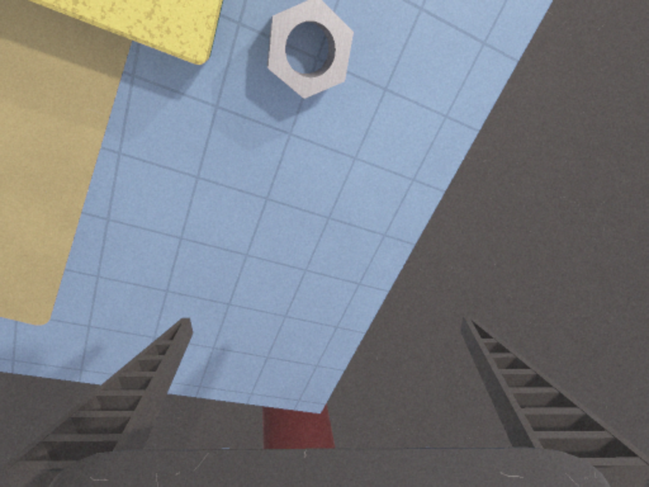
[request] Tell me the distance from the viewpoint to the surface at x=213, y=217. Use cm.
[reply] 23.9 cm.
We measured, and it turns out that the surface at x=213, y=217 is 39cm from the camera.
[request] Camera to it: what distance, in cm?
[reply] 39 cm.
